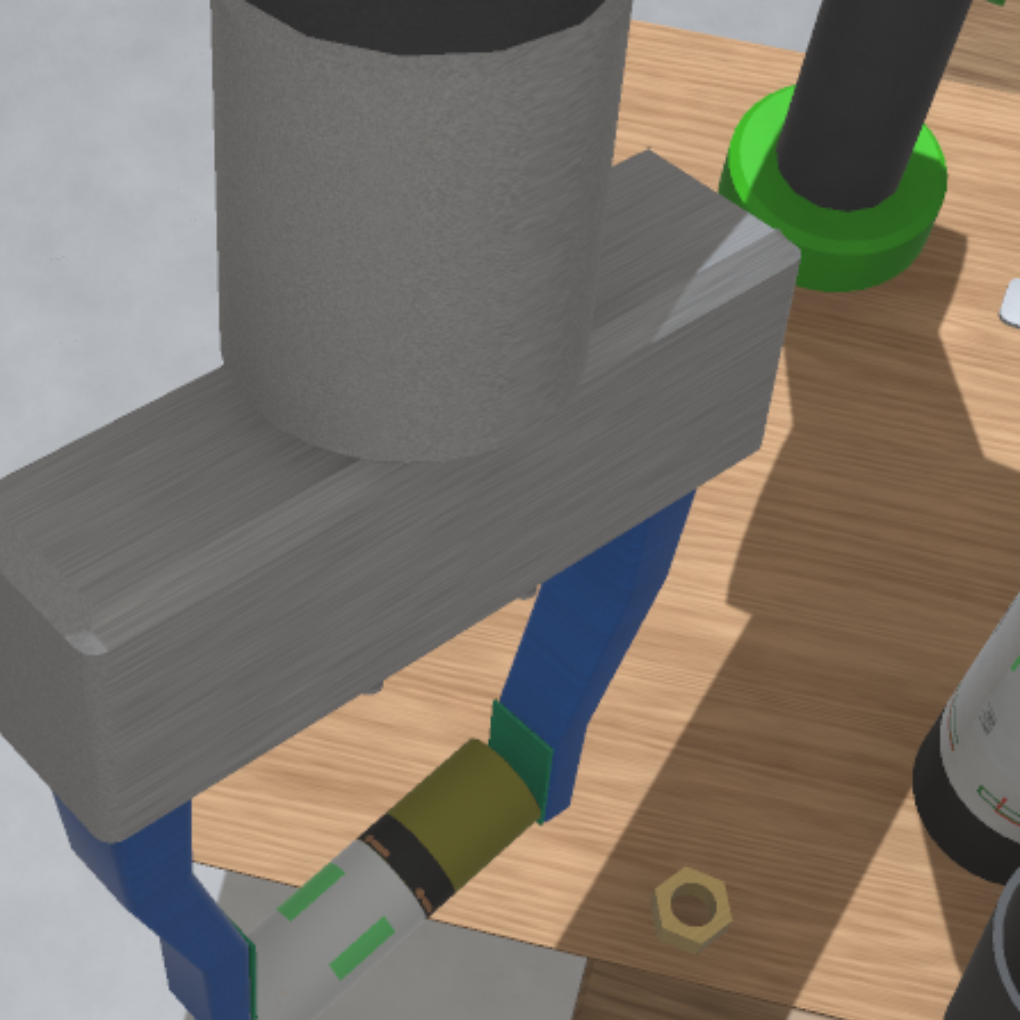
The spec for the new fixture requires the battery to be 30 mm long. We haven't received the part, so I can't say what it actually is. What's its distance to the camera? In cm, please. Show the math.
Real size ≈ 6.6 cm
Edge pixels: (258, 996), (512, 770)
Size in pixels = √((512 − 258)² + (996 − 770)²) = 340 px
Focal length ≈ 2200 px
Distance from the camera = focal length × real size / size in pixels = 2200 × 6.6 / 340 = 42.7 cm
